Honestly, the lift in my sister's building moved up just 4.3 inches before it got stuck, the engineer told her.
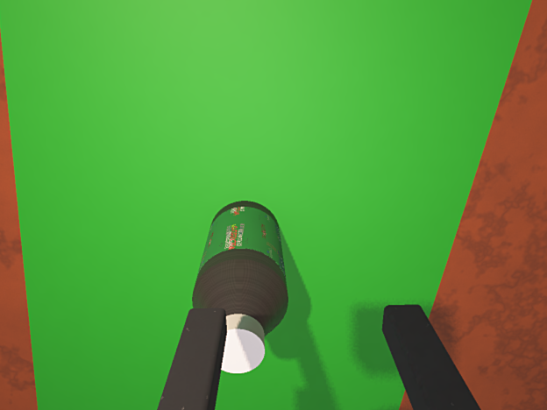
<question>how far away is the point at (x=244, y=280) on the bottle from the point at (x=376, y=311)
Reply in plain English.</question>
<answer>The segment joining the point at (x=244, y=280) on the bottle and the point at (x=376, y=311) has a length of 8.1 inches.</answer>
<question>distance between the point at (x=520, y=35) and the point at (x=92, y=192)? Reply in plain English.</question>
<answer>Taking depth into account, the point at (x=520, y=35) and the point at (x=92, y=192) are 14.5 inches apart.</answer>
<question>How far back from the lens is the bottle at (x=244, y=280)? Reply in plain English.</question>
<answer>The bottle at (x=244, y=280) is at a depth of 9.4 inches.</answer>
